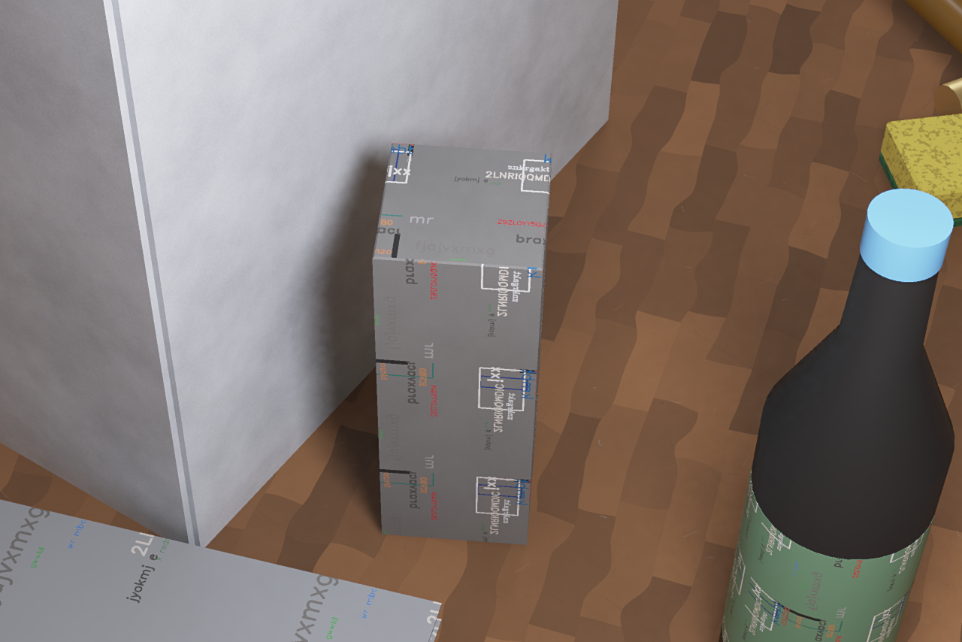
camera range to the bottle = 72.5 cm
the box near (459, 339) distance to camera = 84 cm
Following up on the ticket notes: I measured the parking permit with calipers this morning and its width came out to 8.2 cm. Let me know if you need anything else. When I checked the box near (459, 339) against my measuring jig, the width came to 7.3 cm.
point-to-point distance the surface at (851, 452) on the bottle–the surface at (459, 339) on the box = 19.4 cm
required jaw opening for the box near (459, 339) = 7.3 cm
